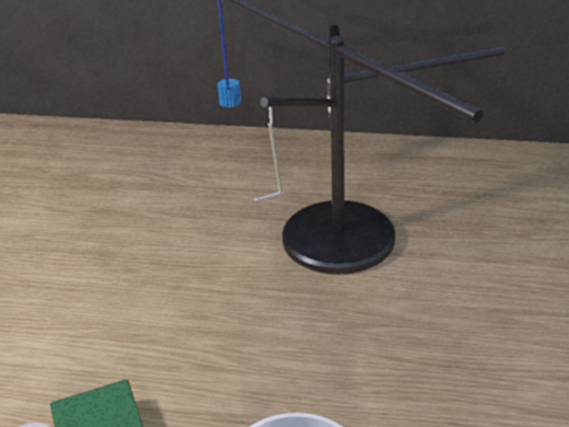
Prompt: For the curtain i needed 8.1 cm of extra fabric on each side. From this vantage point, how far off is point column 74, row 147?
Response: Roughly 107.8 cm

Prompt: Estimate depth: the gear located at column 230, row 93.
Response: Roughly 82.8 cm

